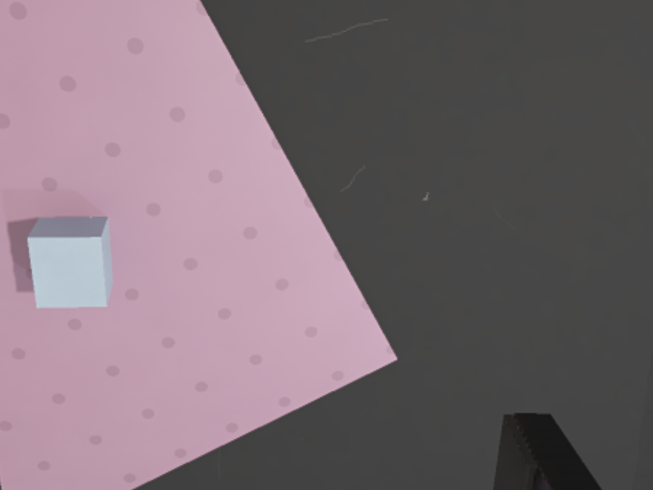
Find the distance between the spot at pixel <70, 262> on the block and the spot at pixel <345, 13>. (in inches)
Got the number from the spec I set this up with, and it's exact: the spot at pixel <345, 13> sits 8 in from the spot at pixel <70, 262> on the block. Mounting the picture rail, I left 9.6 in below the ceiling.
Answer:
8 in
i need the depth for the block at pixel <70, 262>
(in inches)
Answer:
14.3 in
